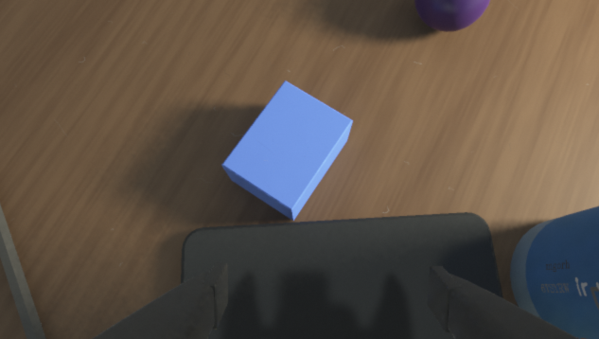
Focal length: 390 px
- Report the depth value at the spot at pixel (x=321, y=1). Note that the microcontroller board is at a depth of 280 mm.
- 254 mm
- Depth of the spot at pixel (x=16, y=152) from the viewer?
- 226 mm
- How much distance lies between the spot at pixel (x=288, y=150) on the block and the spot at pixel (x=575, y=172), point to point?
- 164 mm
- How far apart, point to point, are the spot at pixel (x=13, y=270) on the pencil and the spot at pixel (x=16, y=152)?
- 68 mm
